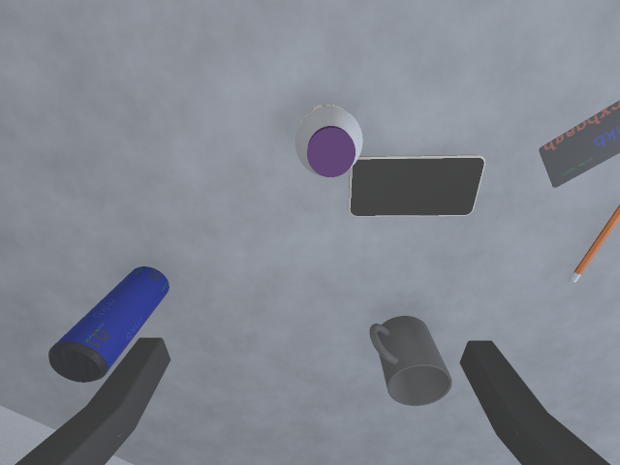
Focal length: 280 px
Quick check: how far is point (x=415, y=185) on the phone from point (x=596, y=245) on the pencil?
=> 9.5 in
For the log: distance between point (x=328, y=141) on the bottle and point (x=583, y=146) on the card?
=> 11.9 in
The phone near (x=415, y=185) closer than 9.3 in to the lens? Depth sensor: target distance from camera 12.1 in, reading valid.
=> nope
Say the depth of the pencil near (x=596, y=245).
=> 13.3 in
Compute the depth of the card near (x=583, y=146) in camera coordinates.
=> 11.5 in
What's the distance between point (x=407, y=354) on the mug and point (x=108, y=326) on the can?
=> 13.1 in
